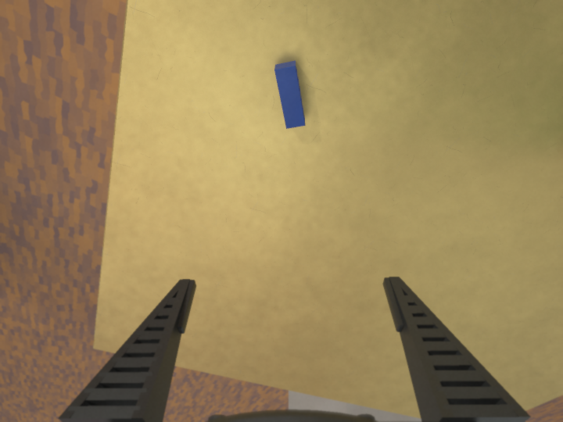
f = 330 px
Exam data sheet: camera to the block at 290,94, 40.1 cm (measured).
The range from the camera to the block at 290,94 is 40.1 cm.
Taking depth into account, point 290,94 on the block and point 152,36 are 17.4 cm apart.
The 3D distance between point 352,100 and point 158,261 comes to 45.8 cm.
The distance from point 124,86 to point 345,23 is 28.4 cm.
